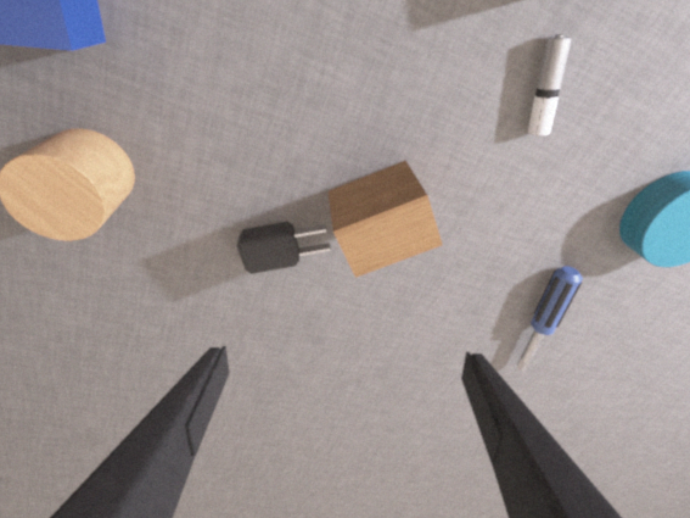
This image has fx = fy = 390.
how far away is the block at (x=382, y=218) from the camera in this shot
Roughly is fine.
That's 18 centimetres.
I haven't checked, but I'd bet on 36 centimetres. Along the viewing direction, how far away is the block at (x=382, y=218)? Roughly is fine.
18 centimetres.
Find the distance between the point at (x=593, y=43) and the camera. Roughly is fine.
18 centimetres, roughly.
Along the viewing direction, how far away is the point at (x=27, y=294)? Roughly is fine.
Roughly 23 centimetres.
